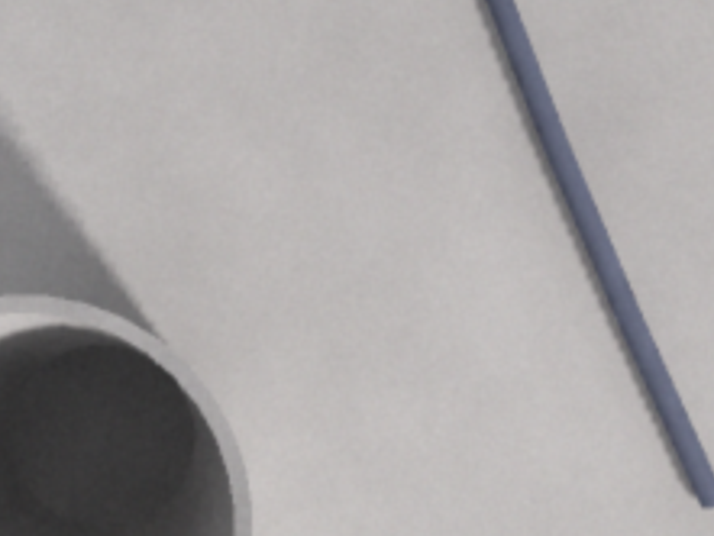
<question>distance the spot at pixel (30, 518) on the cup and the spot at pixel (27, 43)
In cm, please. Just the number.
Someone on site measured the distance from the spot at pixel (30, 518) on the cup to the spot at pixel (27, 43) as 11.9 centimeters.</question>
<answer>11.9</answer>
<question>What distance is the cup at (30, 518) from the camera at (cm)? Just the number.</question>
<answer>25.7</answer>
